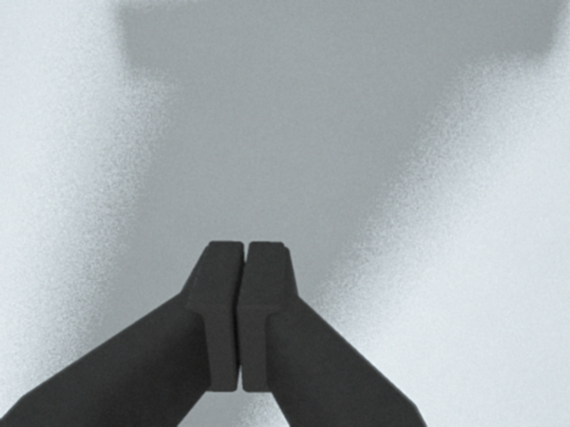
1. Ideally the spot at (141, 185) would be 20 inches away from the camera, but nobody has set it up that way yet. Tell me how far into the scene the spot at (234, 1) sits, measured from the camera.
5 inches.
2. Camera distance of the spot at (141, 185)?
6 inches.
